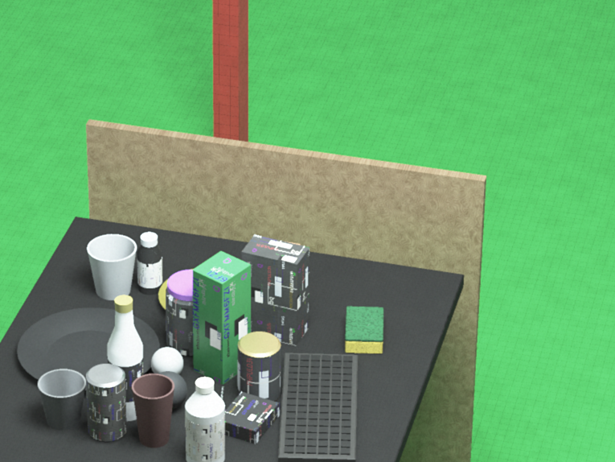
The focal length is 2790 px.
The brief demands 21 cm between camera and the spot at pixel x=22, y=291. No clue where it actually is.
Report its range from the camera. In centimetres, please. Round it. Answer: 657 cm
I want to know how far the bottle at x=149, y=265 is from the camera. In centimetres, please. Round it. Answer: 506 cm
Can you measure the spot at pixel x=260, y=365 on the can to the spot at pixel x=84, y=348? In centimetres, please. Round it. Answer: 36 cm
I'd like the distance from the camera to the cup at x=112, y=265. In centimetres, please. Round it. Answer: 502 cm
